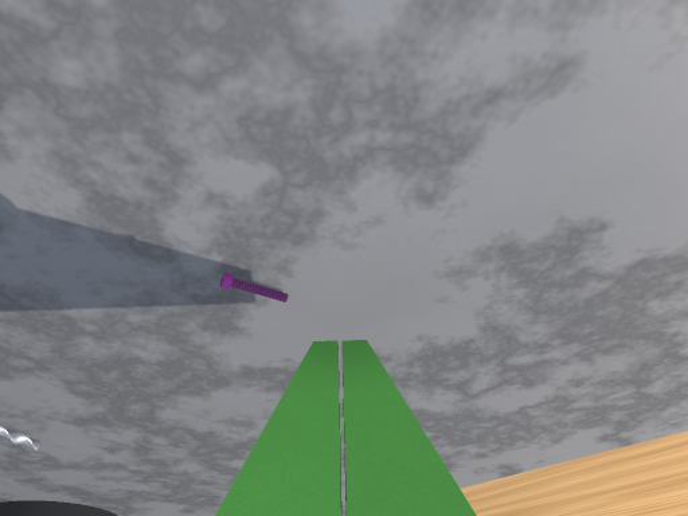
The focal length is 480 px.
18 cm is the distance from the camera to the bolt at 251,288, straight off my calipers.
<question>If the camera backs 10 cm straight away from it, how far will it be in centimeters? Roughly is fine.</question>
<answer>That would be 28 cm.</answer>
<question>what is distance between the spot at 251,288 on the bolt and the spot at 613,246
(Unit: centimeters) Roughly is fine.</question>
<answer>Straight line: 13 cm.</answer>
